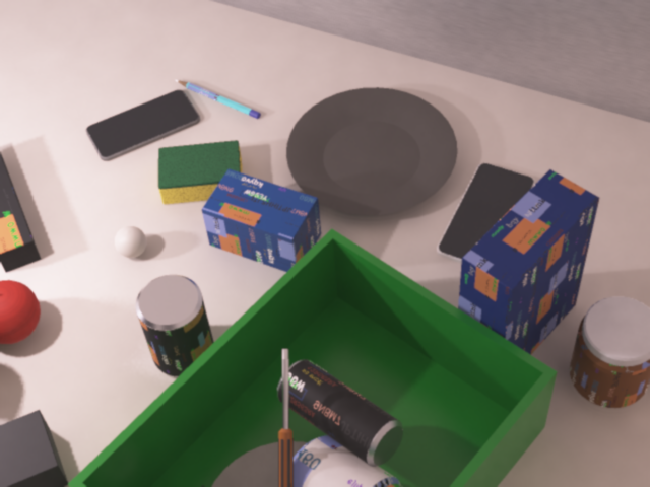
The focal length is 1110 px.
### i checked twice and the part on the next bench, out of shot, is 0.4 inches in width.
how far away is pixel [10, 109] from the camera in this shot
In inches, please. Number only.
61.7

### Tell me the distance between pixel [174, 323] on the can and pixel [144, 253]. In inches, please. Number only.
8.7

